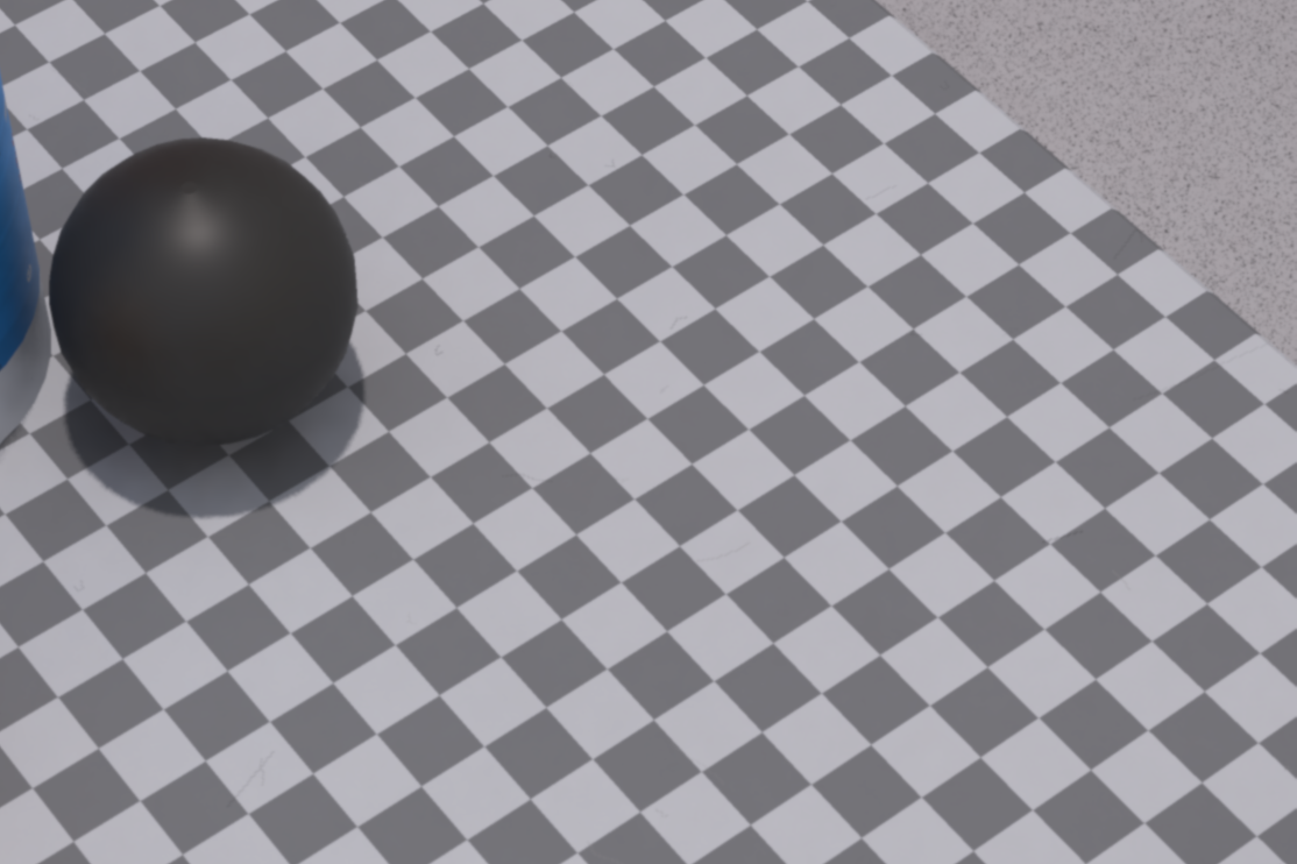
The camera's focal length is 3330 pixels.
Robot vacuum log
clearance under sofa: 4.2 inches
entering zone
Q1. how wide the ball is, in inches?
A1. I'd estimate 1.8 inches.

